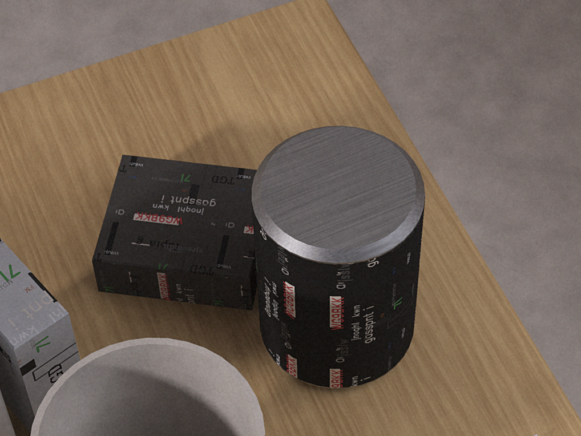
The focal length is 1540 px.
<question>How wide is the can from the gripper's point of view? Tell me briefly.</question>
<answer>About 71 millimeters.</answer>
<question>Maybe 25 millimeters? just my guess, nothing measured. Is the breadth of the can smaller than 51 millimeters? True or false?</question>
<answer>false</answer>
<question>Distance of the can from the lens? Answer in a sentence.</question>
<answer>The can sits about 633 millimeters away.</answer>
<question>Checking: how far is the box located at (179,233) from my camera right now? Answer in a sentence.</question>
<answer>The camera is 742 millimeters from the box located at (179,233).</answer>
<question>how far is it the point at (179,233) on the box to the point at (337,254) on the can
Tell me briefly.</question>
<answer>Roughly 130 millimeters in a straight line.</answer>
